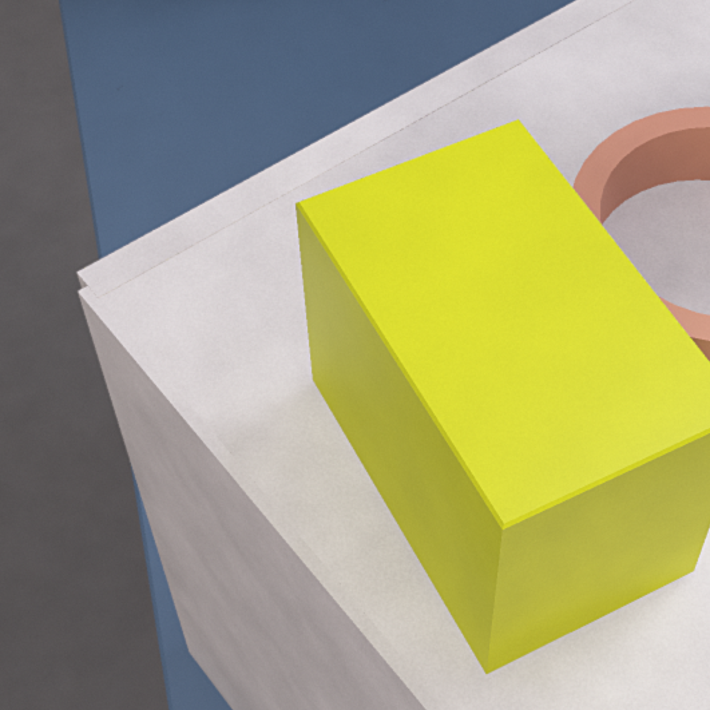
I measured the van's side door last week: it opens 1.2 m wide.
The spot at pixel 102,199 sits 0.822 m from the camera.
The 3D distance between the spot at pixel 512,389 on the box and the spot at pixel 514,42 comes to 0.218 m.
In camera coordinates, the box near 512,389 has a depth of 0.318 m.
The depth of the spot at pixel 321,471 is 0.398 m.
